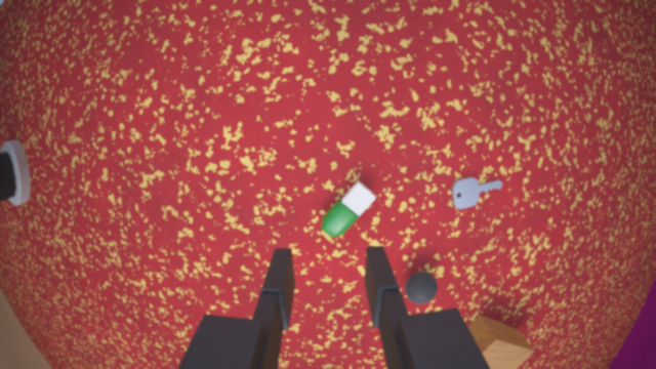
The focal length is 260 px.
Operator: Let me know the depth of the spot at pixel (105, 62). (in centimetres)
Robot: About 15.7 centimeters
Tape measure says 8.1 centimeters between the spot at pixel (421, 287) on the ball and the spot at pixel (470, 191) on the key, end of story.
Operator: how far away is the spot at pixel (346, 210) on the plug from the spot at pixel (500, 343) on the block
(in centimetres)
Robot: About 19.9 centimeters
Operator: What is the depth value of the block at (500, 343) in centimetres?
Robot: About 17.8 centimeters
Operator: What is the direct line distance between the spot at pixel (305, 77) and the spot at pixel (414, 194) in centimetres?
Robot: About 11.2 centimeters
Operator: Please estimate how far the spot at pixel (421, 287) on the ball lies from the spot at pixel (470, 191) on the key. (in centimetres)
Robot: 8.1 centimeters
